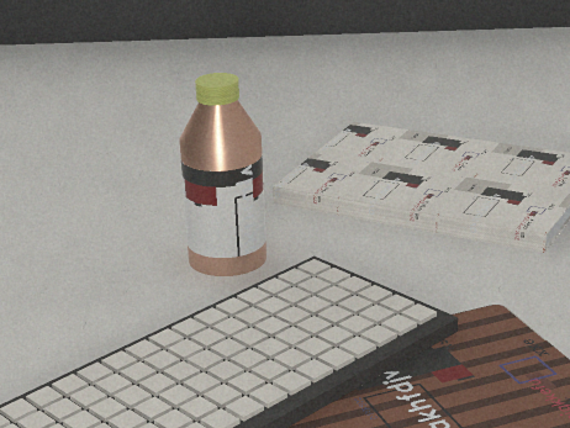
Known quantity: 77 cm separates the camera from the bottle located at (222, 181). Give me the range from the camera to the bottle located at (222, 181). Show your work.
Depth ≈ 77.0 cm (from the question)
Answer: 77.0 cm
